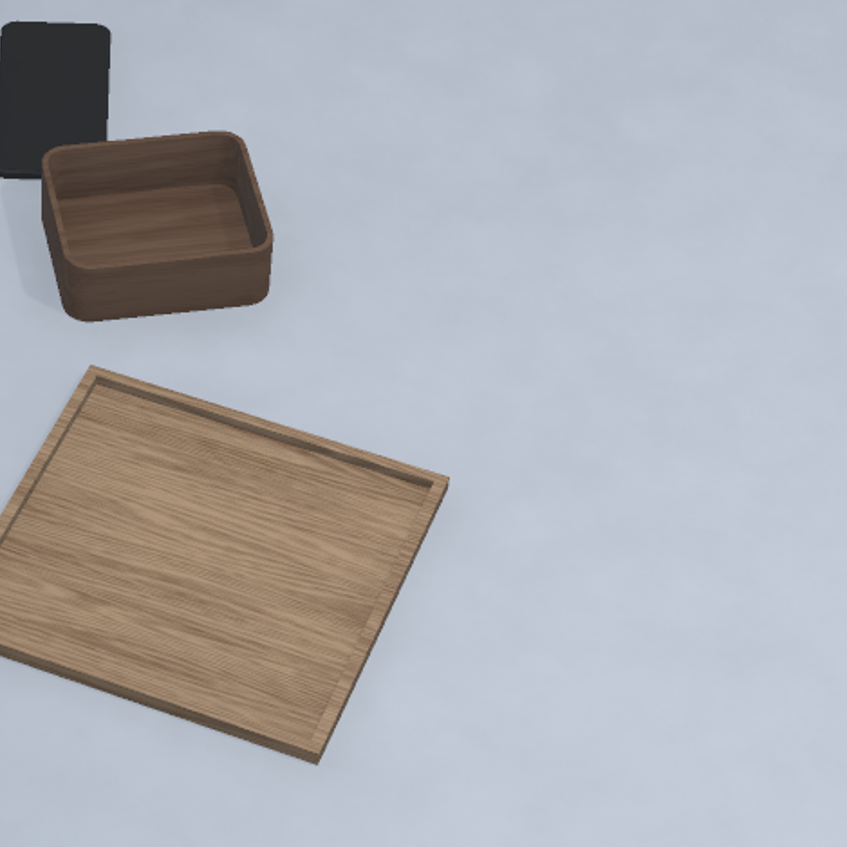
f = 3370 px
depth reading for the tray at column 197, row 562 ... 1.97 m
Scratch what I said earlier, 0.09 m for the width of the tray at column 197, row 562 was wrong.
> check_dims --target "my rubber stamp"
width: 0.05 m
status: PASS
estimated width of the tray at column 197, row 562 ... 0.23 m
